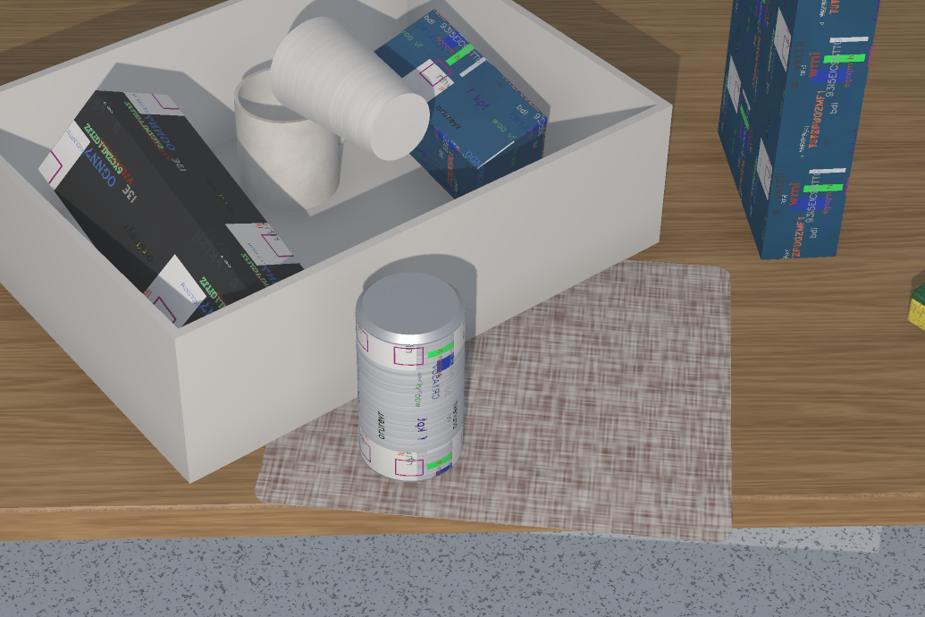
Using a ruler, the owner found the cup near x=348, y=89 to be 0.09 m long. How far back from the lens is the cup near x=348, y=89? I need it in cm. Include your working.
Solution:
Actual size = 9.0 cm (as stated)
Opposite edges: (285, 38), (407, 152)
Size in pixels = √((407 − 285)² + (152 − 38)²) = 167 px
Focal length ≈ 1920 px
Depth = focal length × actual size ÷ size in pixels = 1920 × 9.0 ÷ 167 = 103.5 cm
